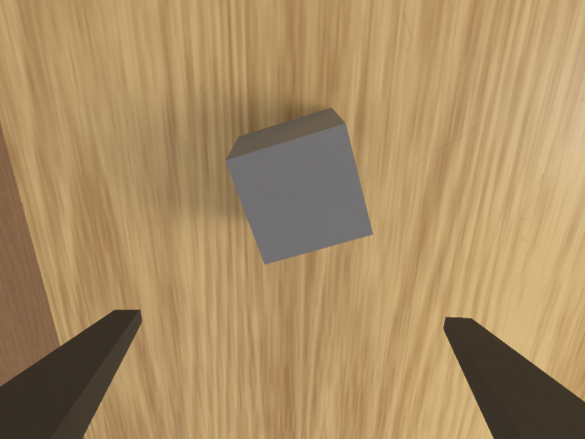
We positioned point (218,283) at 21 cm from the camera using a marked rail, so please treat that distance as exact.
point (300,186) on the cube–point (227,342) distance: 12 cm
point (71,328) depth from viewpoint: 22 cm
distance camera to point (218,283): 21 cm
